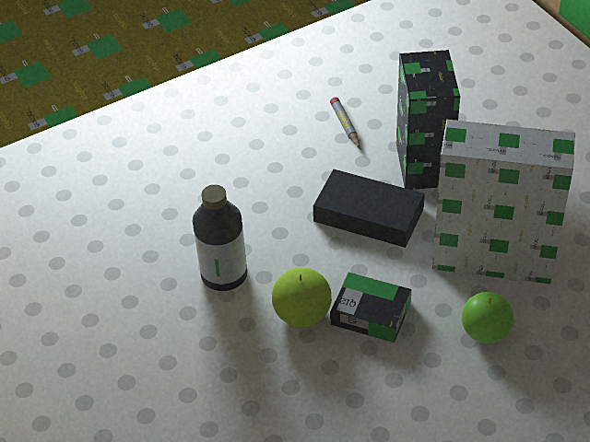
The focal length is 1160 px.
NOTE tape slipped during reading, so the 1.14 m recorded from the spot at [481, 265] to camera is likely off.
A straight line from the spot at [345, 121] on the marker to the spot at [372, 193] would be 0.17 m long.
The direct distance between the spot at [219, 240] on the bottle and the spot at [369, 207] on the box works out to 0.23 m.
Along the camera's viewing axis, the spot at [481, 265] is 1.49 m out.
